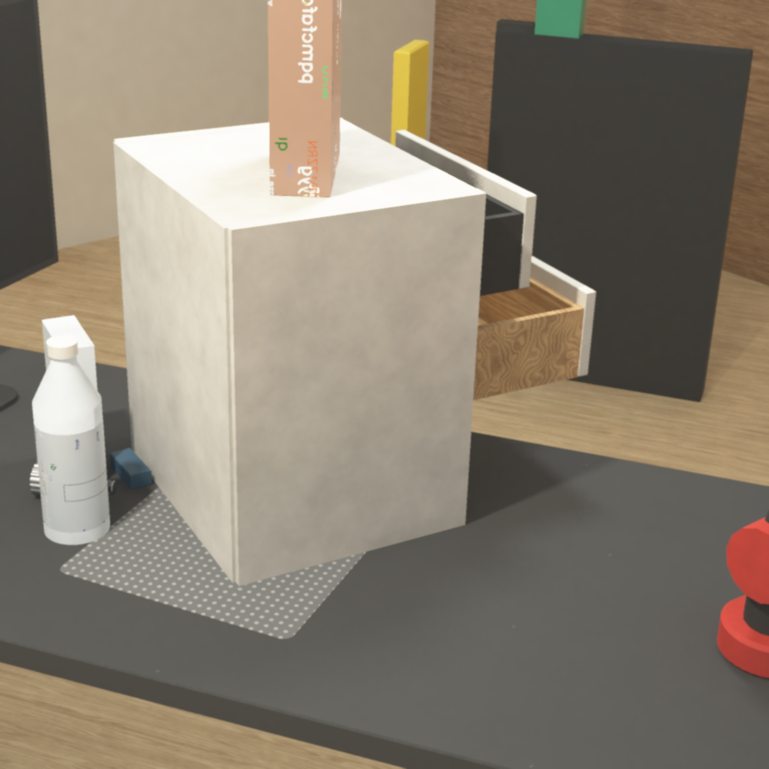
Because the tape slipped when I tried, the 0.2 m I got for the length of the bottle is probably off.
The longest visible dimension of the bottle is 0.22 m.
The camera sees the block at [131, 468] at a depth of 1.52 m.
